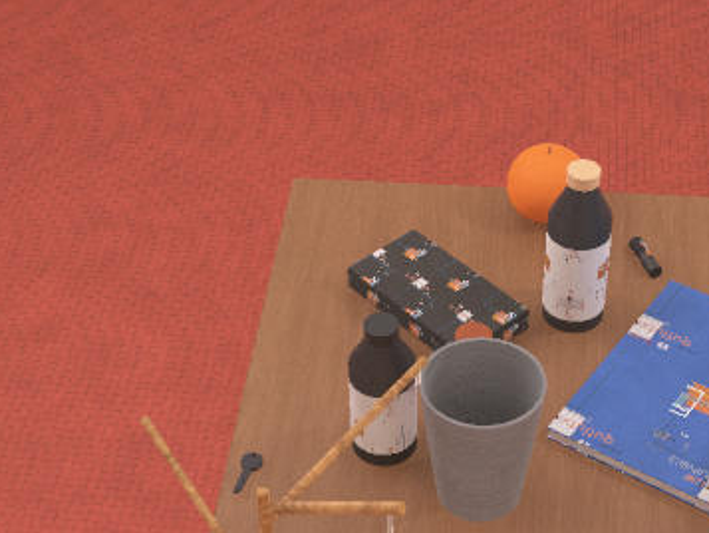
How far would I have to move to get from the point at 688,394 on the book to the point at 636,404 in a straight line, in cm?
5 cm

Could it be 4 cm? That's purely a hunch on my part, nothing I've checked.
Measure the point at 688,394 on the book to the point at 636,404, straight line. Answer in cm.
5 cm

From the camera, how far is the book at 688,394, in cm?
144 cm

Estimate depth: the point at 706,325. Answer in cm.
151 cm

